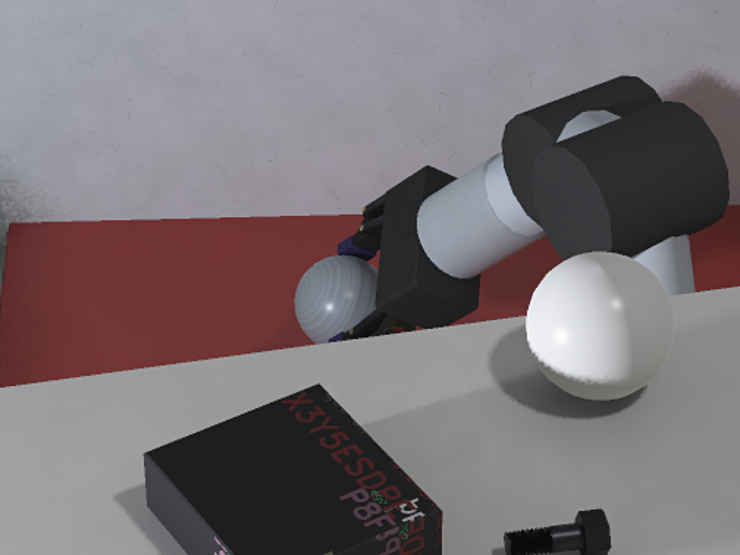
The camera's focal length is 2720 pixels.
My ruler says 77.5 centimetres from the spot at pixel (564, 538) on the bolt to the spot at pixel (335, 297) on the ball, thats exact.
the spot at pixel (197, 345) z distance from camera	178.3 centimetres
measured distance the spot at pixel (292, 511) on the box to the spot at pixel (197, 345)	95.8 centimetres
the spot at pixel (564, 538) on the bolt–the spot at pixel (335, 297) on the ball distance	77.5 centimetres
